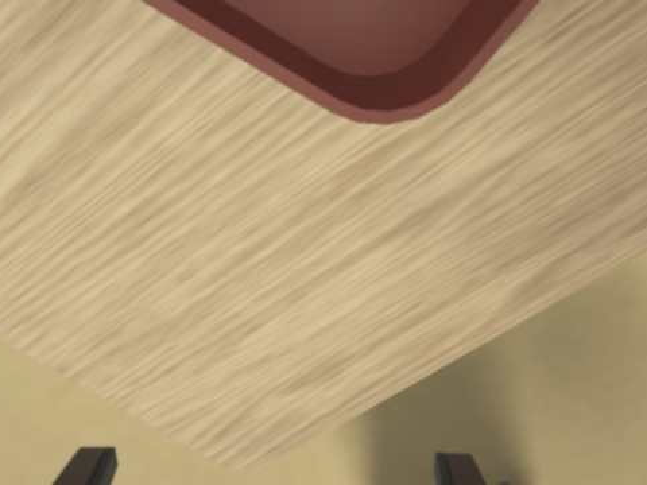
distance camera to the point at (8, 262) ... 403 millimetres
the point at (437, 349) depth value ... 506 millimetres
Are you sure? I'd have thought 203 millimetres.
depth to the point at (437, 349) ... 506 millimetres
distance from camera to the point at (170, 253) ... 416 millimetres
